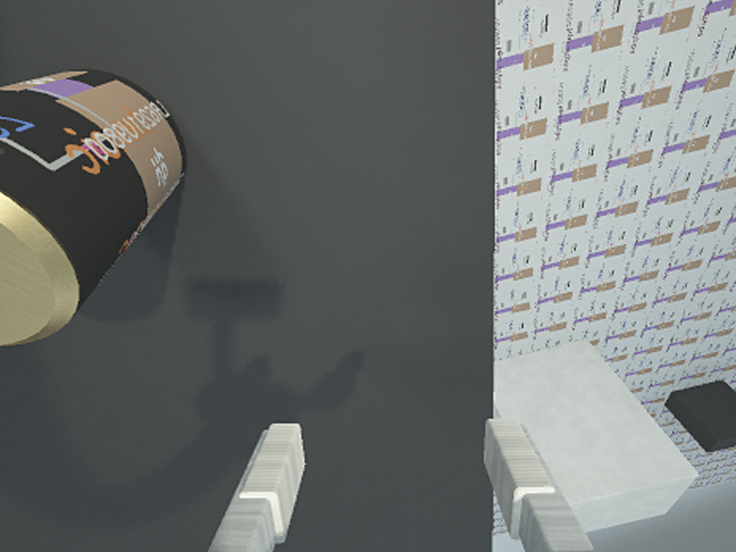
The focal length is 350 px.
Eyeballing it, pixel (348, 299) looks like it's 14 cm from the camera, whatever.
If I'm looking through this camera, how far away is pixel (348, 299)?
27.7 cm

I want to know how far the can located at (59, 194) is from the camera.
10.5 cm

